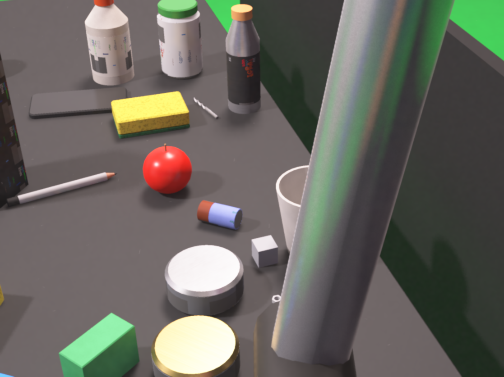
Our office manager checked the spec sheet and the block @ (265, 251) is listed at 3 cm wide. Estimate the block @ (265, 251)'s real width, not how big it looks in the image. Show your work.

True size ≈ 3.0 cm (given)
Answer: 3.0 cm
